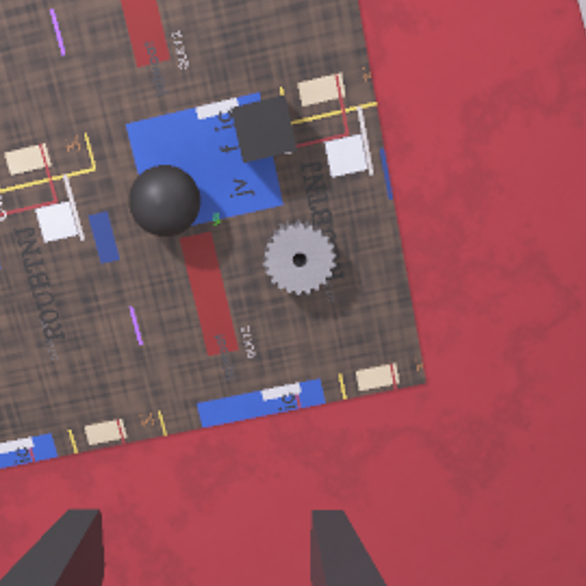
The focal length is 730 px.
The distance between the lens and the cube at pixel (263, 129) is 389 mm.
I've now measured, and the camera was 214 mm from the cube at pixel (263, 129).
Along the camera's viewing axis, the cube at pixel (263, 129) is 214 mm out.
